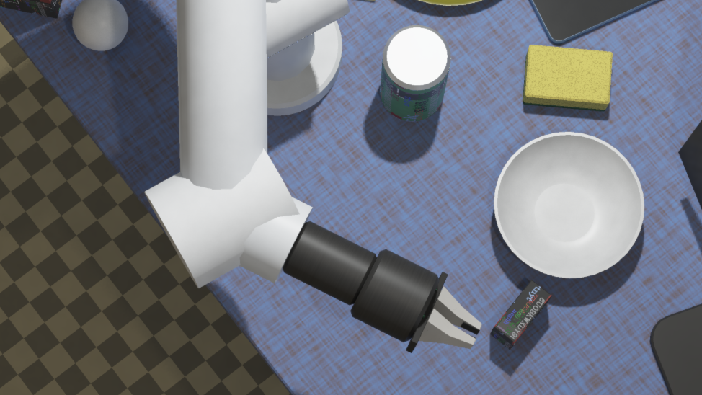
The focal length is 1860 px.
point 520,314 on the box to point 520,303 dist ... 0.01 m
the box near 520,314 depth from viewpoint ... 1.82 m
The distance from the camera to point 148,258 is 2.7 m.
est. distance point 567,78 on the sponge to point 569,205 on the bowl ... 0.12 m
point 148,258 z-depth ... 2.7 m
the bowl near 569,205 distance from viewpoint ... 1.81 m
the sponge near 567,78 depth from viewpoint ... 1.81 m
